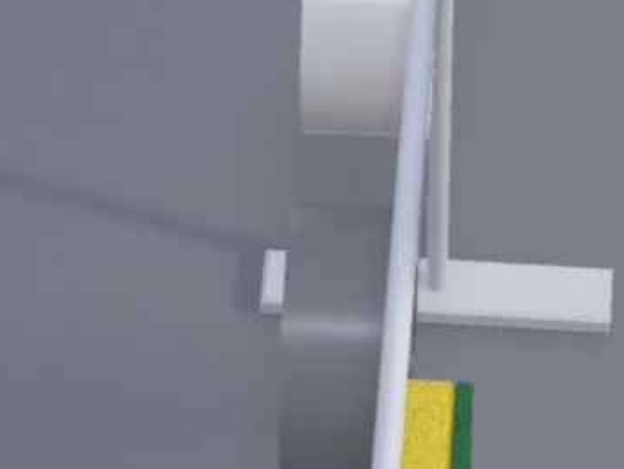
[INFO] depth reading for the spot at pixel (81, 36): 1.88 meters
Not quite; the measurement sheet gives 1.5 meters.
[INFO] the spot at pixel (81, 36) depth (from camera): 1.5 meters
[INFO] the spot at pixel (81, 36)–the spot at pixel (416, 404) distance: 0.48 meters
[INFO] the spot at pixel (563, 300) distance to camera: 1.41 meters
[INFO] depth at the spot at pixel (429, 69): 1.1 meters
